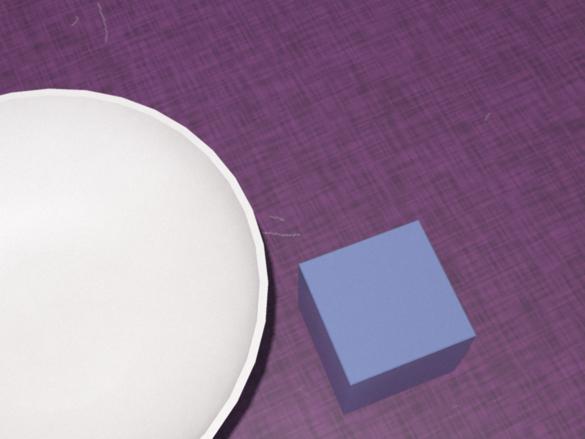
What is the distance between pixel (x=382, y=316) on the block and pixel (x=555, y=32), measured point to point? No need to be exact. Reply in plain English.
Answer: Roughly 19 cm.
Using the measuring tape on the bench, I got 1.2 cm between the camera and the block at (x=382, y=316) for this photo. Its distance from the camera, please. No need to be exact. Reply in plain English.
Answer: That 1.2 cm doesn't fit this picture. I'd estimate 31 cm.
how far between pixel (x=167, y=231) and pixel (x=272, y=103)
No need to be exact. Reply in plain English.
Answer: They're about 8 cm apart.
